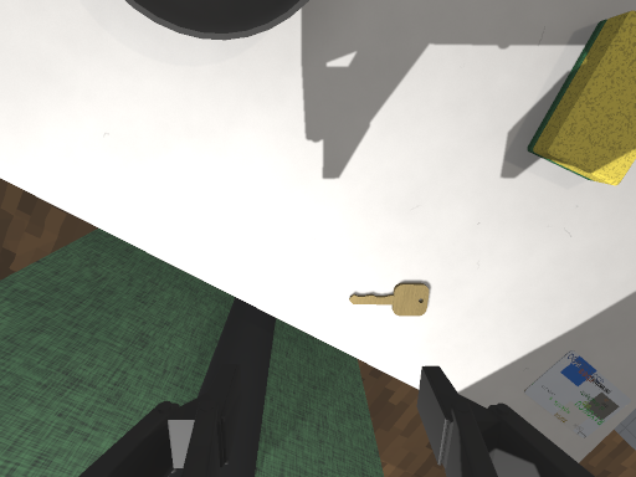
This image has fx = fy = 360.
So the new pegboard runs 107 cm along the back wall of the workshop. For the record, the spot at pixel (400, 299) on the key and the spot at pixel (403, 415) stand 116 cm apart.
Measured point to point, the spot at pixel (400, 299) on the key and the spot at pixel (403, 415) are 116 cm apart.
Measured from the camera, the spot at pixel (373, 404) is 124 cm away.
